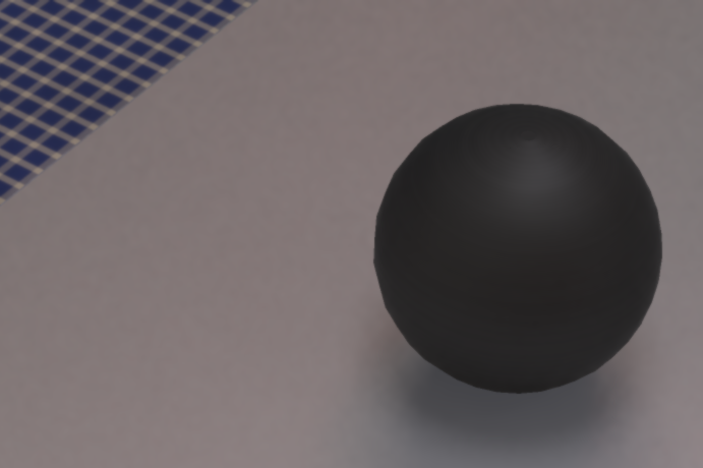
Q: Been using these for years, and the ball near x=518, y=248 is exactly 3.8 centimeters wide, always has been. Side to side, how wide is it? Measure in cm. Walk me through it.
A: True size ~ 3.8 cm (your figure)
There's nothing to calculate: the width is 3.8 cm.
